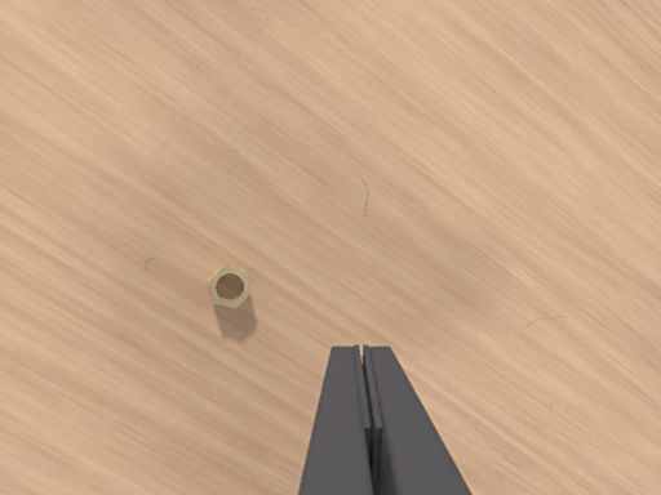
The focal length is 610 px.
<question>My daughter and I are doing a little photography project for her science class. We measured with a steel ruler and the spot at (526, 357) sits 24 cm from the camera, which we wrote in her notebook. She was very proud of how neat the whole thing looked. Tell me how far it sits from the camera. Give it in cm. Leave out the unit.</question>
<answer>24</answer>
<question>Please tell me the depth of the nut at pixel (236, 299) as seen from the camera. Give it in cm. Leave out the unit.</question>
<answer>20.6</answer>
